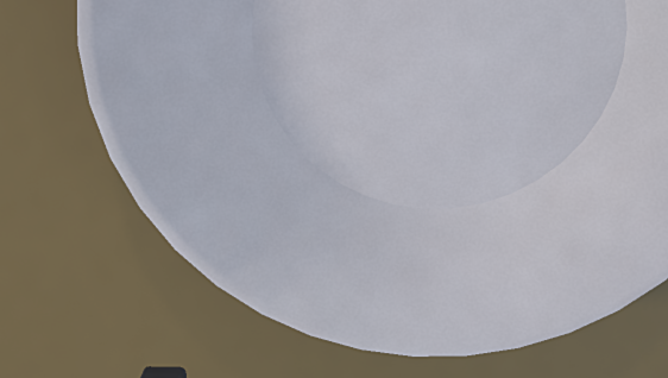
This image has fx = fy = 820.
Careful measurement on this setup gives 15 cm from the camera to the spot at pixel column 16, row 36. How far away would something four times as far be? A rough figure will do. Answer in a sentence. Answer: That comes to 60 cm.
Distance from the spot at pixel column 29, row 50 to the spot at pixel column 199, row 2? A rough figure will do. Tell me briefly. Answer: 4 cm
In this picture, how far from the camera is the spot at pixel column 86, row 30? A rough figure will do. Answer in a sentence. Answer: That's 13 cm.
